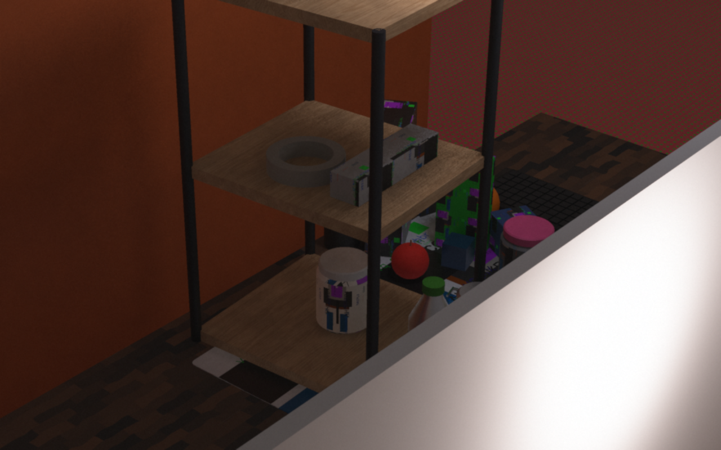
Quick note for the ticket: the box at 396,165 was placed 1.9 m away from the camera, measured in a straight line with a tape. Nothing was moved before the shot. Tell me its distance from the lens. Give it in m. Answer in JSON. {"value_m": 1.9}
